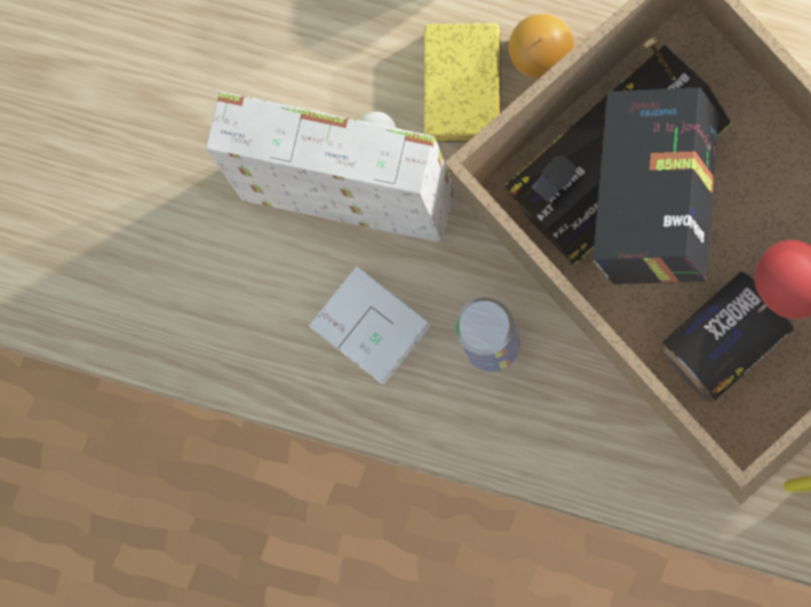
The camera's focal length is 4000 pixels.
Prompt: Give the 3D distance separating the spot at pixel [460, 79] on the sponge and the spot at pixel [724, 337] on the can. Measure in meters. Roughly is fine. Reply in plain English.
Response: The segment joining the spot at pixel [460, 79] on the sponge and the spot at pixel [724, 337] on the can has a length of 0.4 meters.

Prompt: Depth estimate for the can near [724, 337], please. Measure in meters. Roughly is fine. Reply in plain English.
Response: The distance from the camera to the can near [724, 337] is 3.7 meters.

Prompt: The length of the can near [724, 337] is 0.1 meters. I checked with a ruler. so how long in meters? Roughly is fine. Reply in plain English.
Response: Along its longest axis, the can near [724, 337] measures 0.1 meters.

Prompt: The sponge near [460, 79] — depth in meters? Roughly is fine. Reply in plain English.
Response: In camera coordinates, the sponge near [460, 79] has a depth of 3.7 meters.

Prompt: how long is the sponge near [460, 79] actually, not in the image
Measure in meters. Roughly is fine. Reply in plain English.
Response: Along its longest axis, the sponge near [460, 79] measures 0.1 meters.

